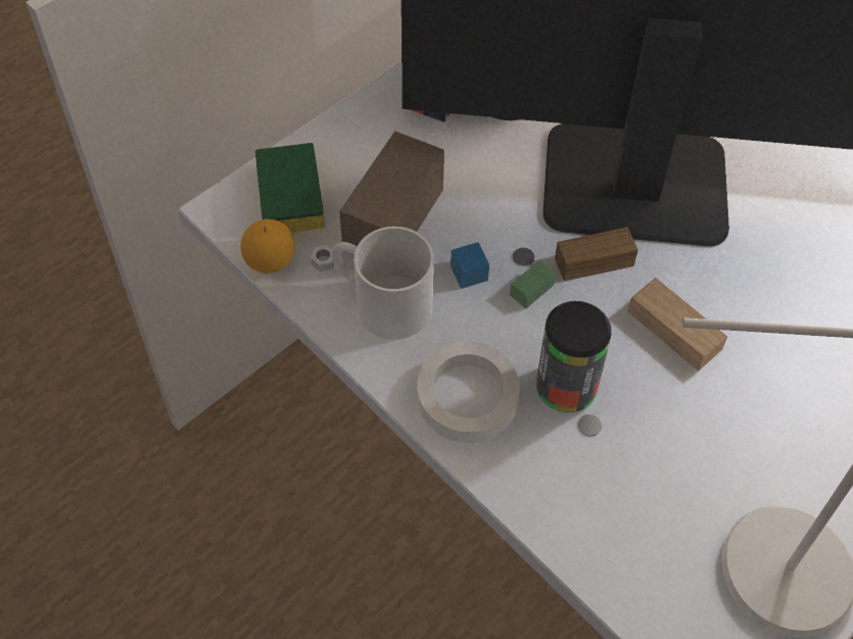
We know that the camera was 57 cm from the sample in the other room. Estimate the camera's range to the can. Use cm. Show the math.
Real size ≈ 6.4 cm
Edge pixels: (540, 351), (604, 361)
Apparent size = √((604 - 540)² + (361 - 351)²) = 65 px
Focal length ≈ 1160 px
Distance from the camera = focal length × real size / apparent size = 1160 × 6.4 / 65 = 114.2 cm
